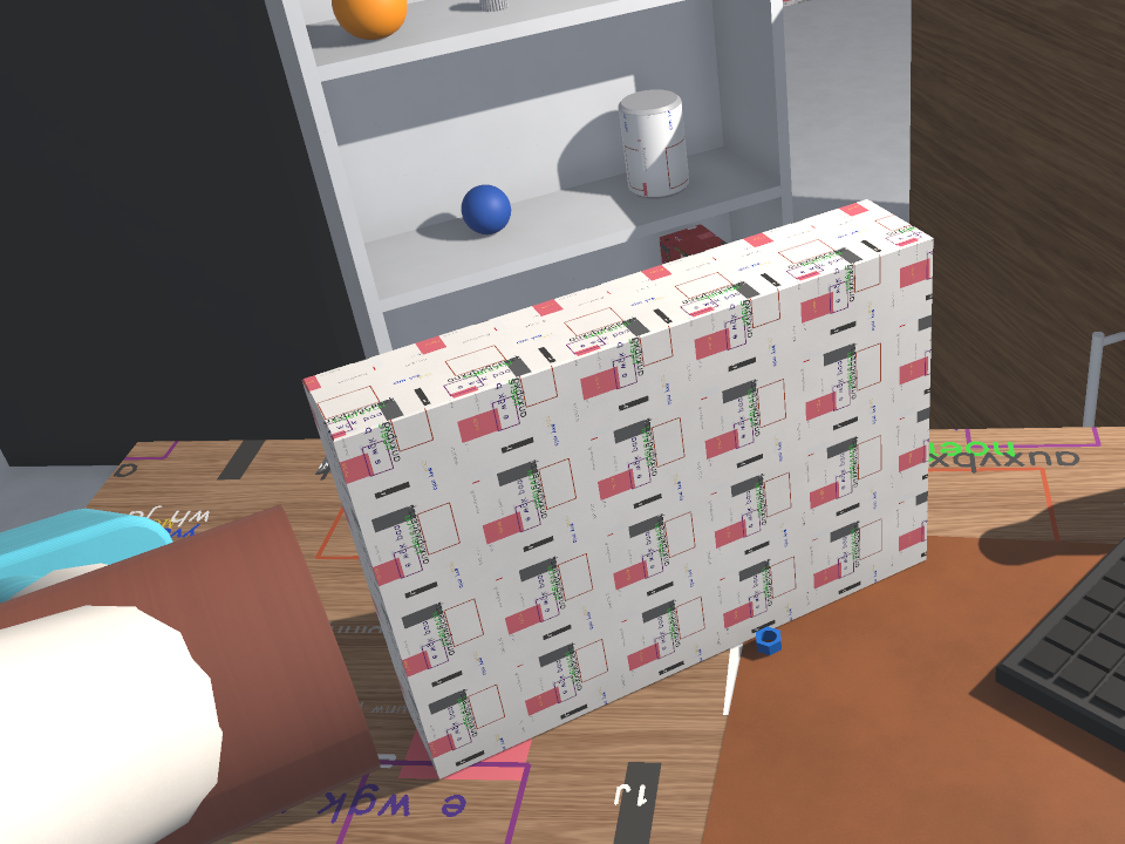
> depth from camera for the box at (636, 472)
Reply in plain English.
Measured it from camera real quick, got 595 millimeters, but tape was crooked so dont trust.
The camera is 559 millimeters from the box at (636, 472).
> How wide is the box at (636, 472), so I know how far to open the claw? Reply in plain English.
Close to 287 millimeters.
